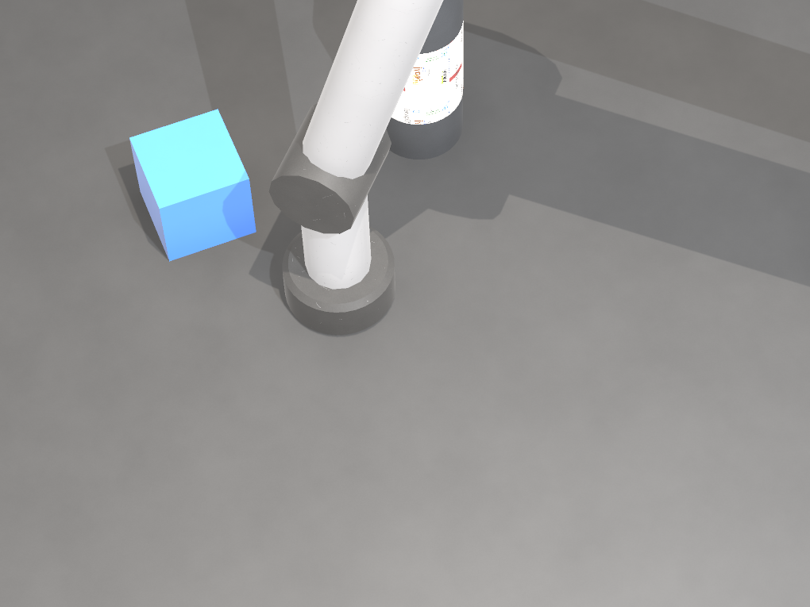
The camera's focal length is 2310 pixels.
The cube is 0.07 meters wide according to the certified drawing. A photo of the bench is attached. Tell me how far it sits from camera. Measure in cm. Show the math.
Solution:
Real span = 7.0 cm (from the question)
Edge pixels: (145, 200), (243, 168)
Span in the image = √((243 − 145)² + (200 − 168)²) = 103 px
Depth = focal length × real span / span in the image = 2310 × 7.0 / 103 = 157.0 cm
